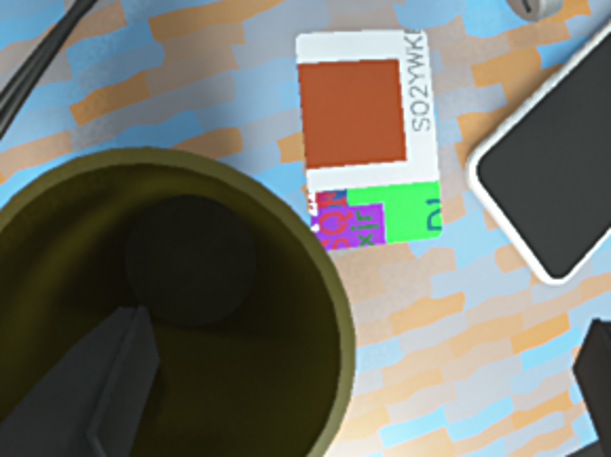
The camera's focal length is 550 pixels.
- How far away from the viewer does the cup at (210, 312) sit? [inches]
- ~8.4 in
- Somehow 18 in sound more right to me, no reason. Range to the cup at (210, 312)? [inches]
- ~8.4 in
